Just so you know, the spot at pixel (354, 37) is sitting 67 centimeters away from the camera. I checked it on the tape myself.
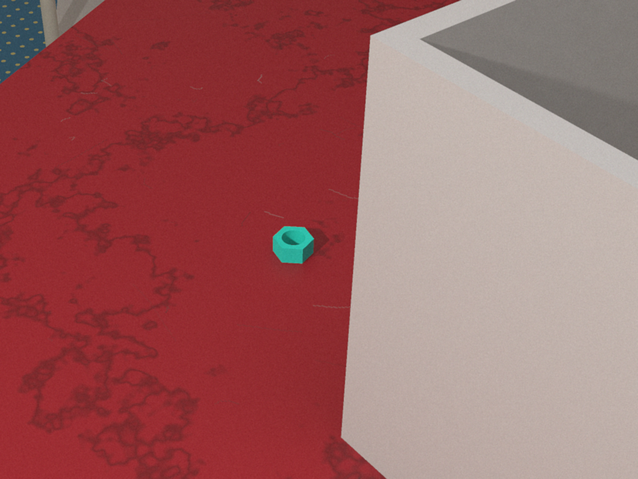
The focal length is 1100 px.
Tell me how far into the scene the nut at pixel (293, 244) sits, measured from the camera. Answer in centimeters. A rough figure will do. 51 centimeters
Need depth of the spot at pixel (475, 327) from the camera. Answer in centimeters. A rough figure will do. 33 centimeters
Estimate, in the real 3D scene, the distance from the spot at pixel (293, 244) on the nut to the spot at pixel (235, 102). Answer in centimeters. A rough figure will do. 13 centimeters
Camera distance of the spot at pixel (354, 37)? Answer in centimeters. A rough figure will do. 67 centimeters
